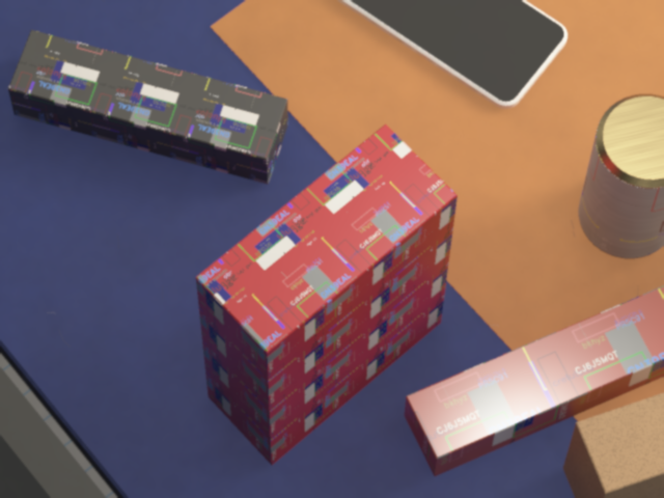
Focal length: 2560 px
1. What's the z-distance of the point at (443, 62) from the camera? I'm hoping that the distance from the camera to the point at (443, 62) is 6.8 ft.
5.8 ft
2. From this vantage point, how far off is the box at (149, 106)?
5.6 ft
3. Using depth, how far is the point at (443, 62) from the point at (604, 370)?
0.8 ft
